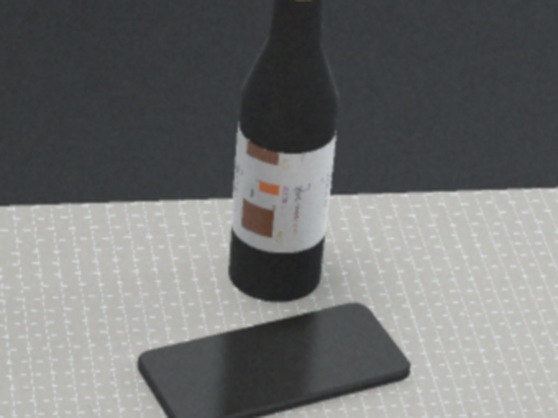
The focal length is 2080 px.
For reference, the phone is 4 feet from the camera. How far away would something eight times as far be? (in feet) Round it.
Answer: 32 feet
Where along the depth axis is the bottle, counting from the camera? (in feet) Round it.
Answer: about 4 feet
